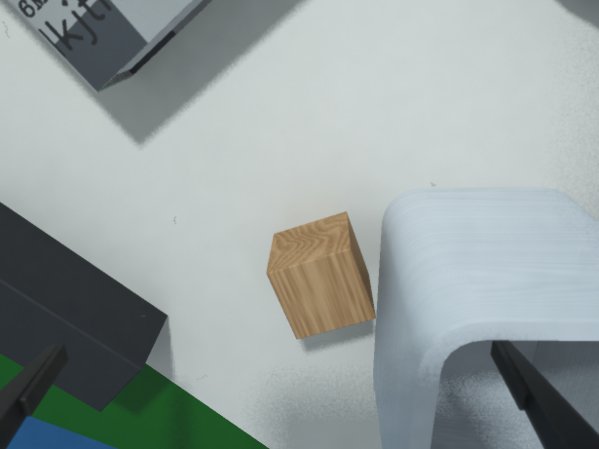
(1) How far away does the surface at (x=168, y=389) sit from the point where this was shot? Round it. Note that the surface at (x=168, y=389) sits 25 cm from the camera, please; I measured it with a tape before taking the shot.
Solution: 25 cm
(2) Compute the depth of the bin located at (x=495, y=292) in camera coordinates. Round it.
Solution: 13 cm
